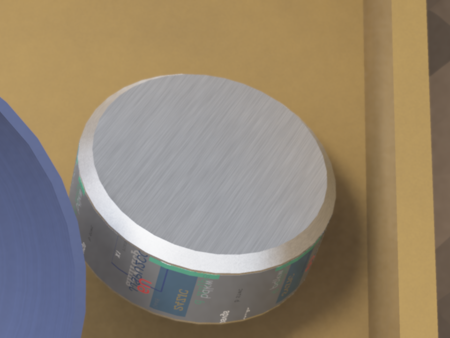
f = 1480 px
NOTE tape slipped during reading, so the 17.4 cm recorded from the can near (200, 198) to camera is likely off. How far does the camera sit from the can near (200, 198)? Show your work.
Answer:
Real size ≈ 8.2 cm
Opposite edges: (75, 162), (323, 236)
Size in pixels = √((323 - 75)² + (236 - 162)²) = 259 px
Distance = focal length · real size / size in pixels = 1480 · 8.2 / 259 = 46.9 cm
